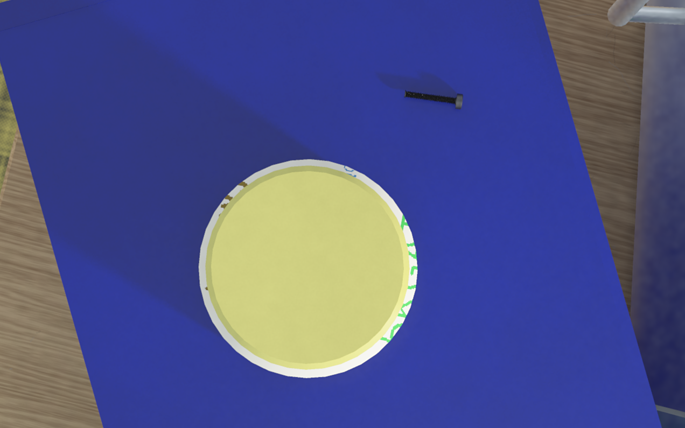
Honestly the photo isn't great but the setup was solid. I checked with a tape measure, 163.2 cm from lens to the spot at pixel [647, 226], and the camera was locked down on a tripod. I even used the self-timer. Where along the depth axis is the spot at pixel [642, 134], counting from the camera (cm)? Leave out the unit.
168.7

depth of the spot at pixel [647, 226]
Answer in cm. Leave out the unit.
163.2

